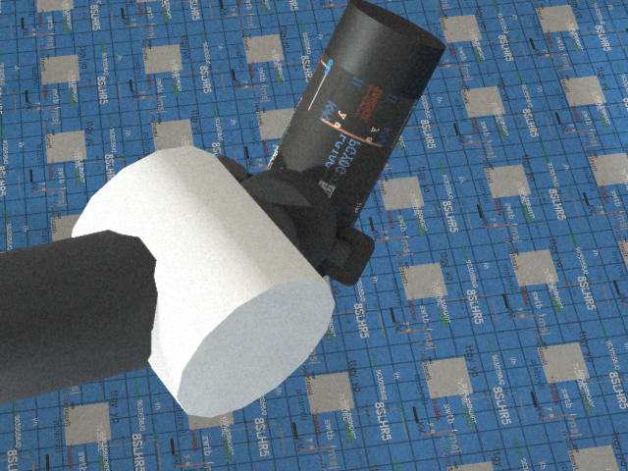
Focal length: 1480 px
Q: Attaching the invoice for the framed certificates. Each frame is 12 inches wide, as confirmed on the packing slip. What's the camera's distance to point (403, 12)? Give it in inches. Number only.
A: 103.1
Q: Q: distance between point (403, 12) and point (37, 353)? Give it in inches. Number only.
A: 75.4
